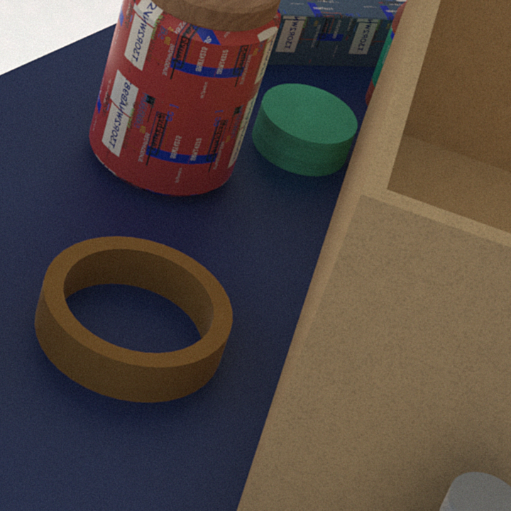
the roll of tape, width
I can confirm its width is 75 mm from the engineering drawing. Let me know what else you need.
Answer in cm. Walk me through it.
Actual span = 7.5 cm (your figure)
So the width is 7.5 cm.
